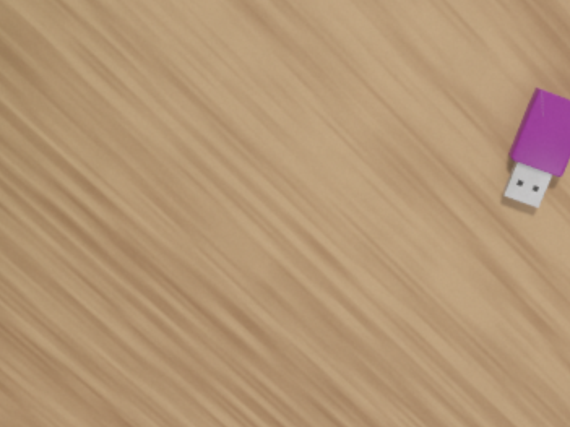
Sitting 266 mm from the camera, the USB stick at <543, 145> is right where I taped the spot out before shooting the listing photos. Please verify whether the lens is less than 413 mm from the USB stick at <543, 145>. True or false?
True.
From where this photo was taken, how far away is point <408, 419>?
317 mm.
